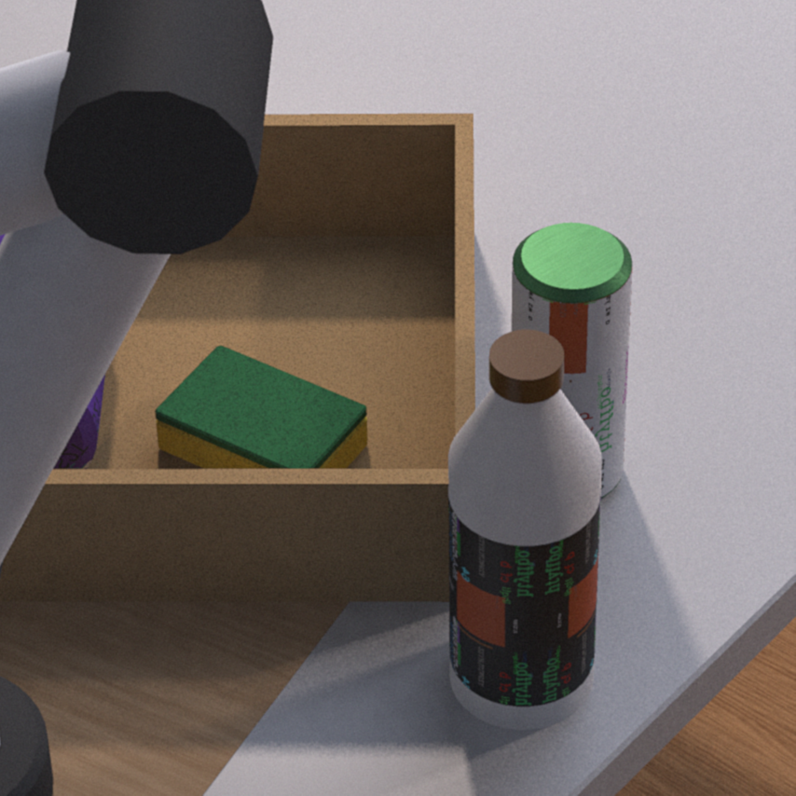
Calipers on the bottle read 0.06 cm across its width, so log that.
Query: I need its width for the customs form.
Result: I think there's been a mix-up: it looks like 0.06 meters, not 0.06 cm.
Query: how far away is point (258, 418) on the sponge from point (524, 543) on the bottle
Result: ~0.22 meters
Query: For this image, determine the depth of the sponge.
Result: ~1.49 meters
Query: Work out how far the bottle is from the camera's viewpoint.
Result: ~1.3 meters
